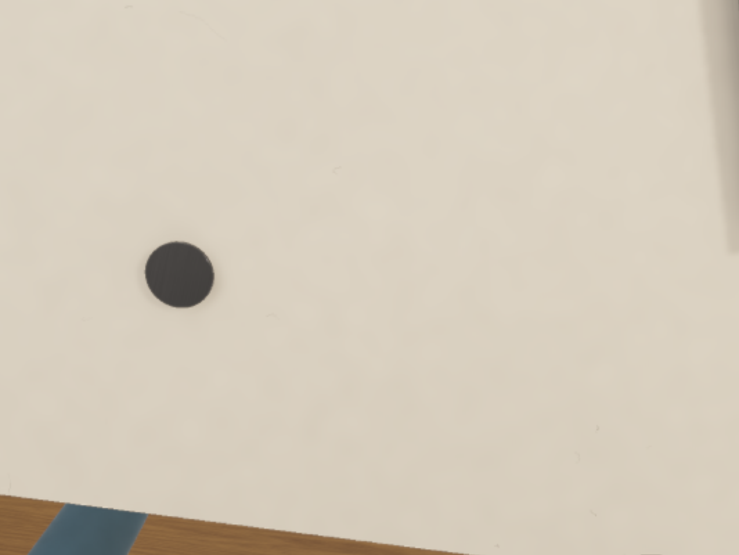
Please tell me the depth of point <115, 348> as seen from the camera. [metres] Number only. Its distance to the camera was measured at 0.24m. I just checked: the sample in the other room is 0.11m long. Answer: 0.24
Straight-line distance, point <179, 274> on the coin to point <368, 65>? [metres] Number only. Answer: 0.104
